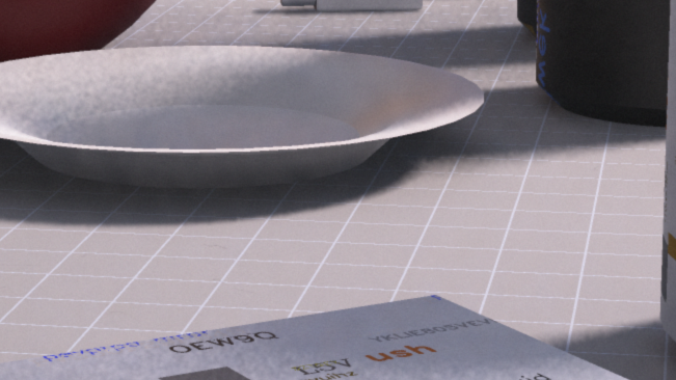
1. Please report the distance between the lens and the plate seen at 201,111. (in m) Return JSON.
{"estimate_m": 0.62}
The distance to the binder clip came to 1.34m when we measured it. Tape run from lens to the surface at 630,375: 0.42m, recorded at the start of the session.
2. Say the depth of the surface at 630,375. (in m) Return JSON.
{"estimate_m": 0.42}
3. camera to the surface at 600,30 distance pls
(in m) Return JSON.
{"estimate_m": 0.63}
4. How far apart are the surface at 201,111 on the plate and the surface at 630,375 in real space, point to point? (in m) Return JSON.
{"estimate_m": 0.24}
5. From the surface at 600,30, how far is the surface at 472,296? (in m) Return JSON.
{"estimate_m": 0.18}
